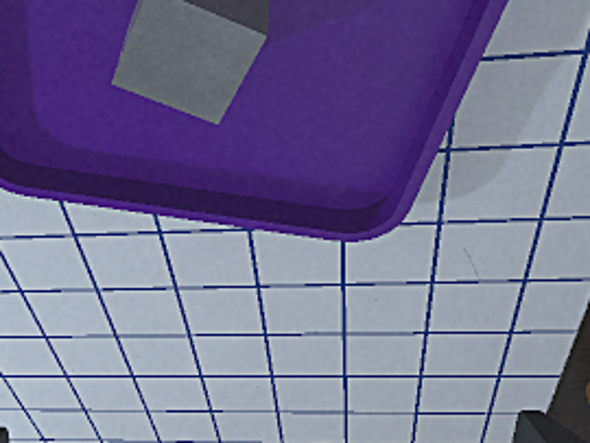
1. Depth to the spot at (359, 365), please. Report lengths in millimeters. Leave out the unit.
491
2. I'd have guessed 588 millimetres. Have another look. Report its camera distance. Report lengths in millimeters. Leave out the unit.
491
